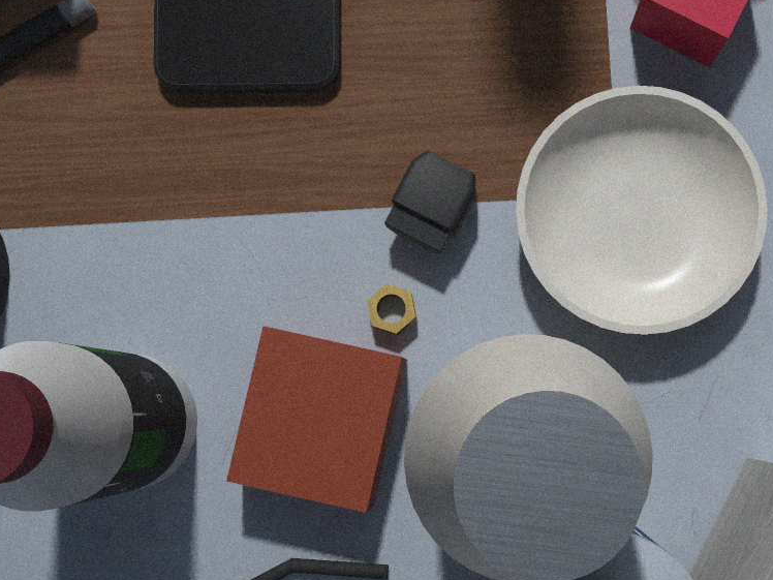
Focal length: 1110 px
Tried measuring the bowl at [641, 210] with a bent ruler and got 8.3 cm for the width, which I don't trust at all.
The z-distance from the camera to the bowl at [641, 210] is 40.6 cm.
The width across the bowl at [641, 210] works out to 8.8 cm.
